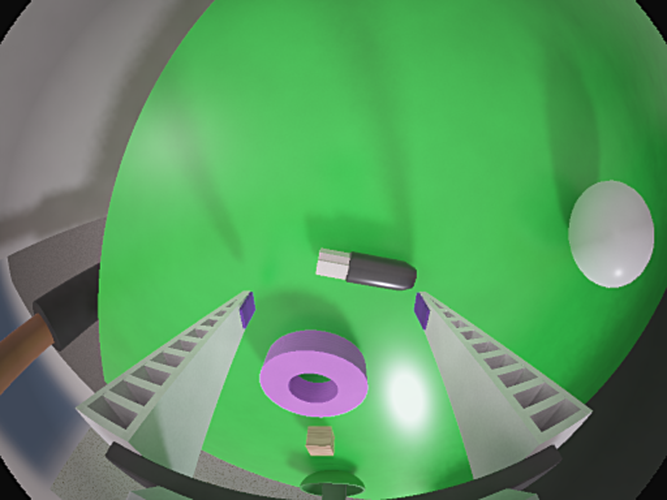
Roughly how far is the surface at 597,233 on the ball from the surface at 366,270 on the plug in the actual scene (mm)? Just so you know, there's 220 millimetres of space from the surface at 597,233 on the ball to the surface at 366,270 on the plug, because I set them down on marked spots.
220 millimetres.
